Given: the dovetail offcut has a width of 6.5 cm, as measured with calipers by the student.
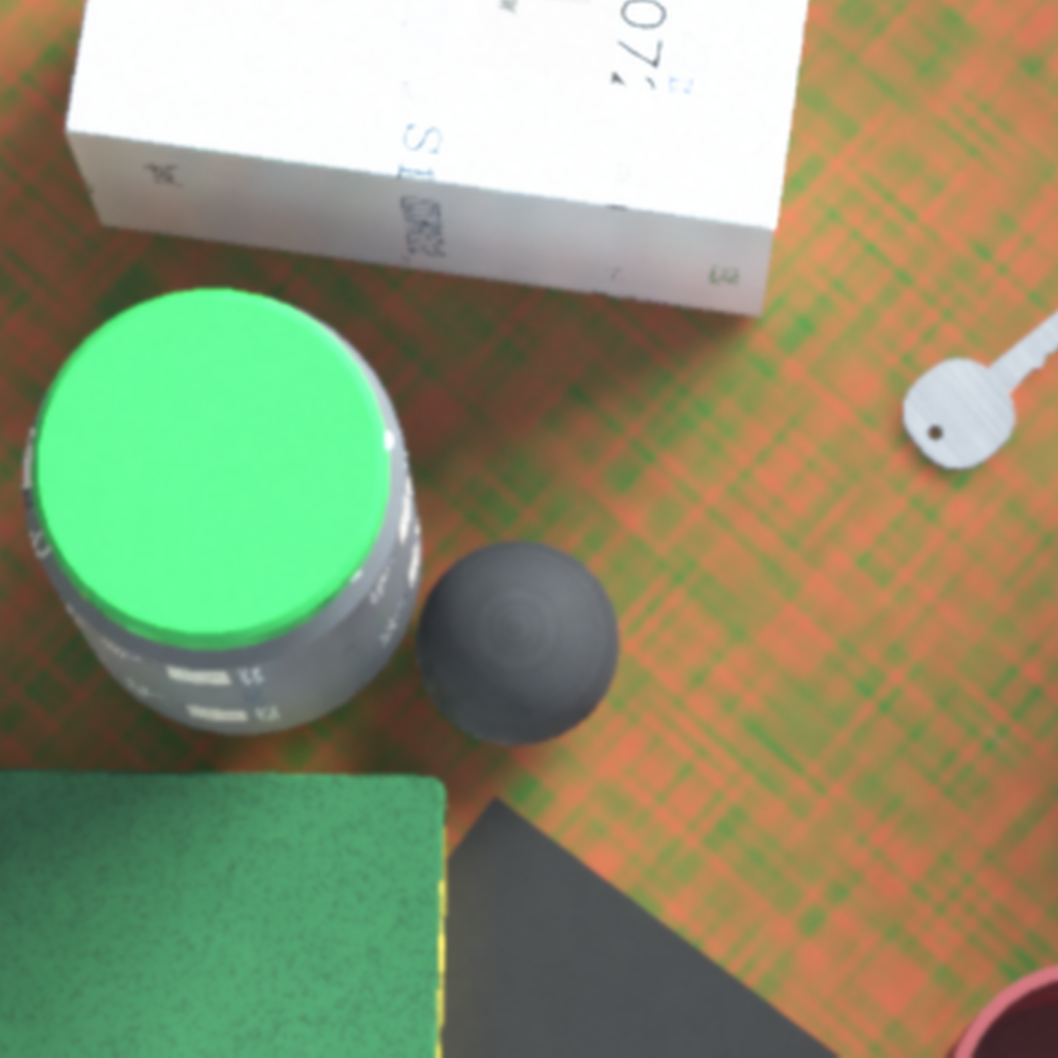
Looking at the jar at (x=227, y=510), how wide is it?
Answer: 8.1 cm wide.
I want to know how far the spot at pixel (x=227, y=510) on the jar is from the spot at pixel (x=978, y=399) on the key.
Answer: 22.4 cm
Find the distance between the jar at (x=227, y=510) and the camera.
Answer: Close to 119.1 cm.
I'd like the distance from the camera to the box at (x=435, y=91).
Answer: 124.9 cm from the camera.
